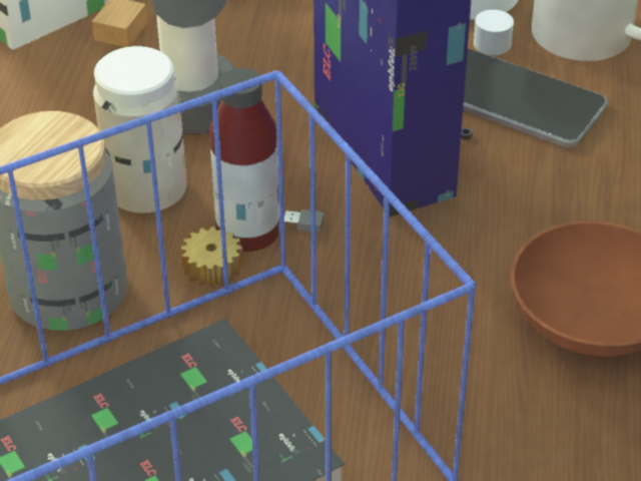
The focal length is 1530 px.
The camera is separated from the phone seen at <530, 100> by 1288 mm.
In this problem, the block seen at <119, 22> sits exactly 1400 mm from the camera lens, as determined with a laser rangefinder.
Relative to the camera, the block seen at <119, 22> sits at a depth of 1400 mm.
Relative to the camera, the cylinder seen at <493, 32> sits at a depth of 1379 mm.
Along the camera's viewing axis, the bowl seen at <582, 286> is 1173 mm out.
